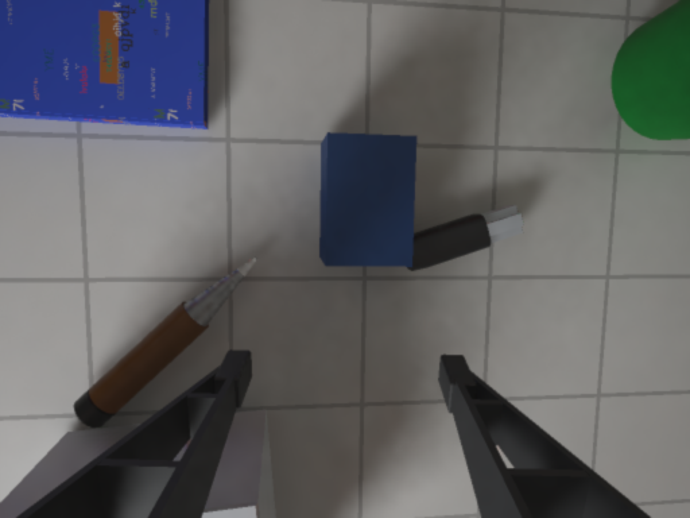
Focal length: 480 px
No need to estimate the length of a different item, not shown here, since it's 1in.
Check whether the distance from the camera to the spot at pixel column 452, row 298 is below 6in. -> no
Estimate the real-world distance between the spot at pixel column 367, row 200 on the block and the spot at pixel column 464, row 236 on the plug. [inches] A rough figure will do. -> roughly 2in
